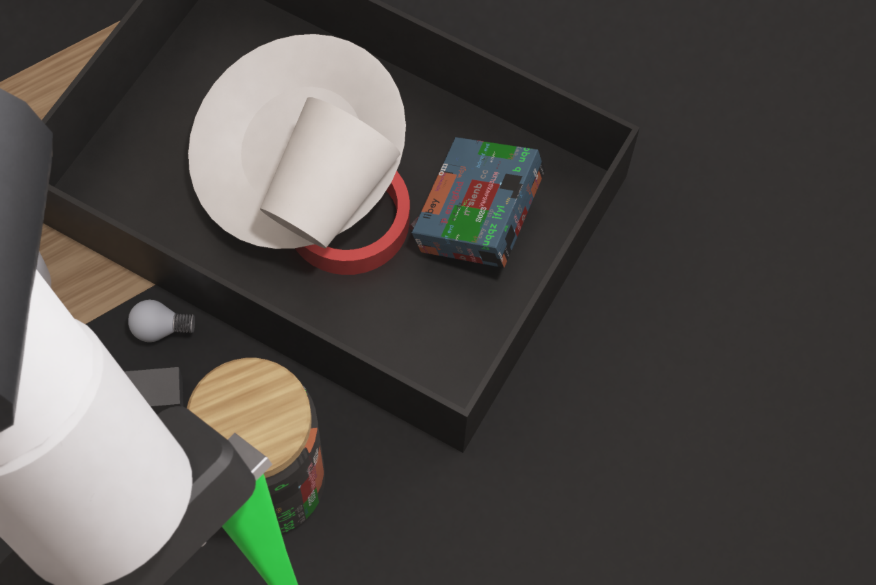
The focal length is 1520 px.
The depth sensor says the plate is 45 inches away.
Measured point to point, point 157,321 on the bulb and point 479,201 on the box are 10 inches apart.
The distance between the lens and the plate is 45 inches.
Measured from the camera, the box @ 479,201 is 43 inches away.
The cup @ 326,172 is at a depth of 41 inches.
